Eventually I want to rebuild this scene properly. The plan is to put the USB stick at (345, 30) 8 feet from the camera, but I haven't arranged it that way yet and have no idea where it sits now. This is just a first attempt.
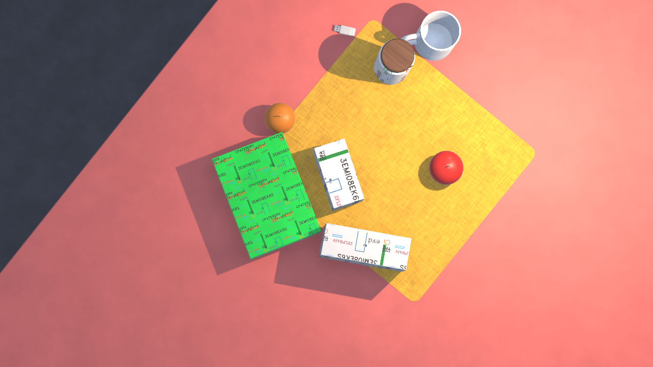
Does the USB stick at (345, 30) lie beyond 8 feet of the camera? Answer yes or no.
yes
